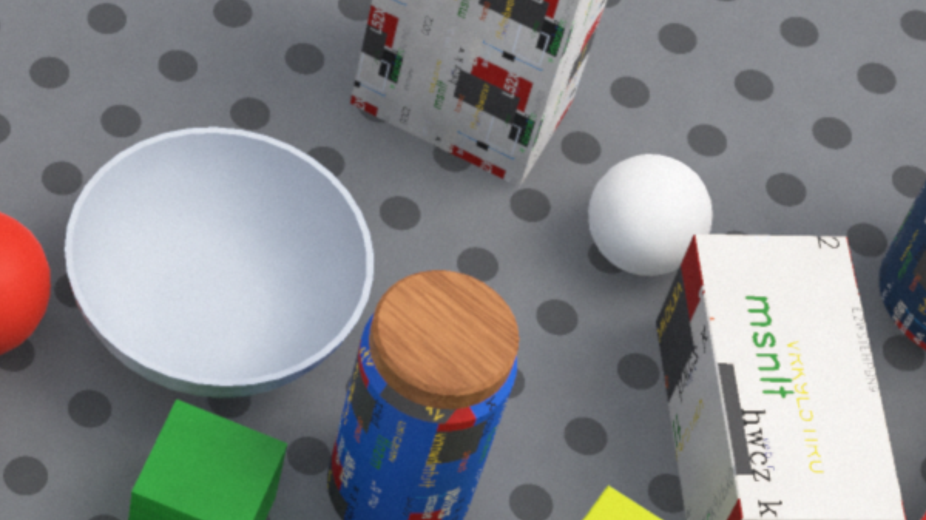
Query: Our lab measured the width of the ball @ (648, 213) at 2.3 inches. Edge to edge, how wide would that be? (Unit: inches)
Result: 2.3 inches
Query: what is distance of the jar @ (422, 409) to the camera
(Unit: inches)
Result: 47.4 inches
